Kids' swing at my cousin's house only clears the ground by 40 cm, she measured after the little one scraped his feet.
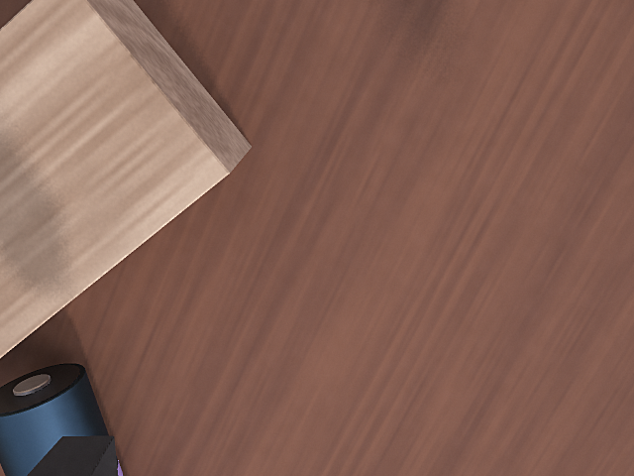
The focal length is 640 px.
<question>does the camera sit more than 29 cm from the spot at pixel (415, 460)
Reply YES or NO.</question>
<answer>NO</answer>
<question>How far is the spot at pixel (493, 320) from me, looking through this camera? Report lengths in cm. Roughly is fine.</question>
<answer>17 cm</answer>
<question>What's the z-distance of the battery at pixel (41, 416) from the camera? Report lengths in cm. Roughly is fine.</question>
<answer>15 cm</answer>
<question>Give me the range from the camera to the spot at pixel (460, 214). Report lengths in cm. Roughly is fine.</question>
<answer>16 cm</answer>
